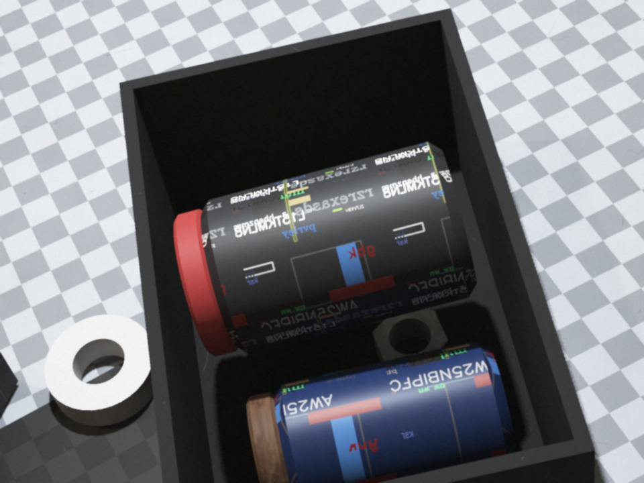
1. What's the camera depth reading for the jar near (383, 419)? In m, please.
0.724 m
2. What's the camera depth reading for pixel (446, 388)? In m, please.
0.727 m
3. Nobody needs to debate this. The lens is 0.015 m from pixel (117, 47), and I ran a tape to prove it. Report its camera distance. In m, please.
About 1.027 m, going by the photo. Is 0.015 m a typo?
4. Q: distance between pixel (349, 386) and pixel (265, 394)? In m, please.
0.049 m
